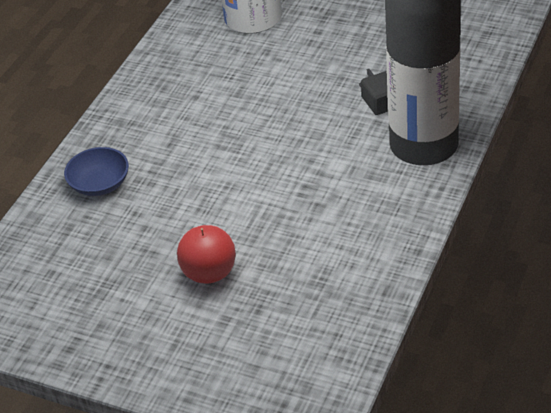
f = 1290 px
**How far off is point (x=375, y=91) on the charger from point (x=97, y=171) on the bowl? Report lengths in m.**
0.37

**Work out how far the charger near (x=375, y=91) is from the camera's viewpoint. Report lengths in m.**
1.67

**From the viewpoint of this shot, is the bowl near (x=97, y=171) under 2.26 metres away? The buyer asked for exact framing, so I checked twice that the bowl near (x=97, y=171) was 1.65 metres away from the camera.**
yep

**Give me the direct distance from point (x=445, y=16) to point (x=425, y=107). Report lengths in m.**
0.13

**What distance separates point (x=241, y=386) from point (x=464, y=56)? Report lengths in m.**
0.62

